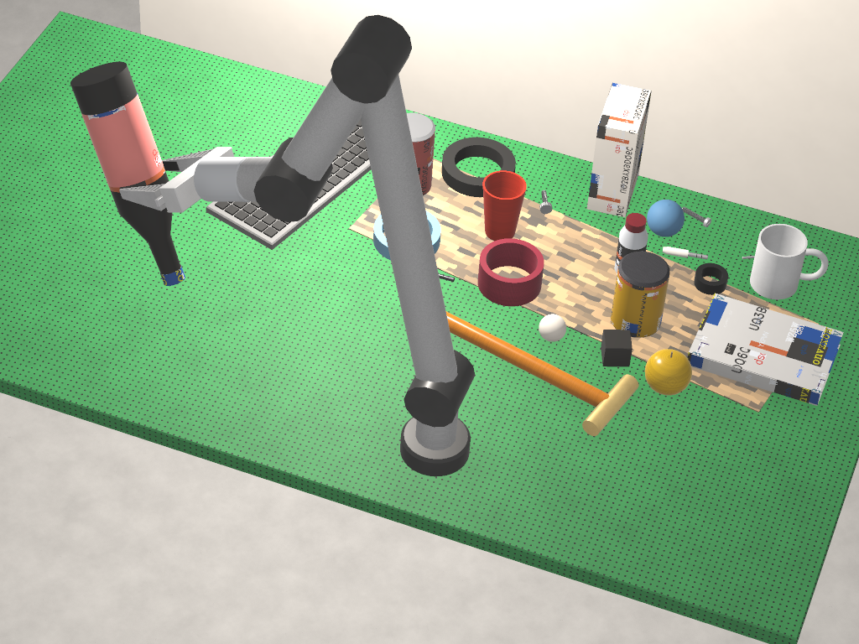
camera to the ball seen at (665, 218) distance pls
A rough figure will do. 3.4 metres
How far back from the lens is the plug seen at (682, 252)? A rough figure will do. 3.4 metres
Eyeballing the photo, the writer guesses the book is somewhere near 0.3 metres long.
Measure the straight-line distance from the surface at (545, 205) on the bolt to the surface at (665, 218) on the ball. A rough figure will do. 0.2 metres
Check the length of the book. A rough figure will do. 0.2 metres
